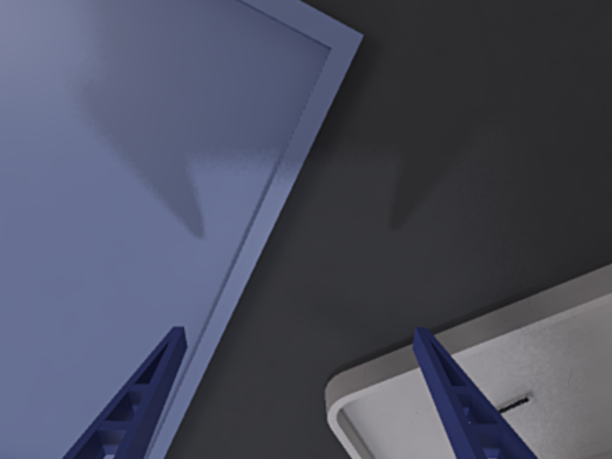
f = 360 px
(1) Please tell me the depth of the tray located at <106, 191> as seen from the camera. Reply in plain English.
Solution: Along the camera's viewing axis, the tray located at <106, 191> is 14.5 cm out.
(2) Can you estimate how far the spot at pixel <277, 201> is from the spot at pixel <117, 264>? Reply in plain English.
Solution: From the spot at pixel <117, 264> to the spot at pixel <277, 201> it is 7.9 cm.
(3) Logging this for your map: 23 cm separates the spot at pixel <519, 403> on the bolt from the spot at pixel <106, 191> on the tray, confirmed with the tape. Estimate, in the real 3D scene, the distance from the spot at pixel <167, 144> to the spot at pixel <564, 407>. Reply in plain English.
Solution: The direct distance between the spot at pixel <167, 144> and the spot at pixel <564, 407> works out to 24.4 cm.
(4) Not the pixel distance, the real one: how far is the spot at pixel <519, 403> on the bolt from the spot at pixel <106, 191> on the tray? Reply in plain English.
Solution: As the crow flies, the spot at pixel <519, 403> on the bolt to the spot at pixel <106, 191> on the tray is 23 cm.
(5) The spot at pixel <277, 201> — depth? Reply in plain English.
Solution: The spot at pixel <277, 201> sits 14.3 cm from the camera.
